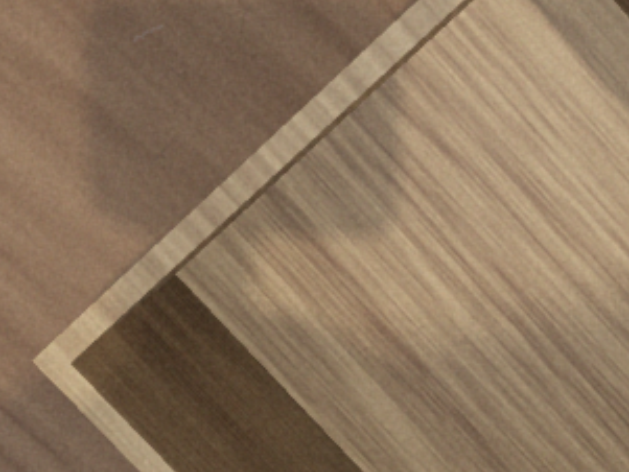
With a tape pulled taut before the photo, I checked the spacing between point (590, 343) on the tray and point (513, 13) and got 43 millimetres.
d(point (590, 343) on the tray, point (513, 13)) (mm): 43
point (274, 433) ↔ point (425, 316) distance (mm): 24
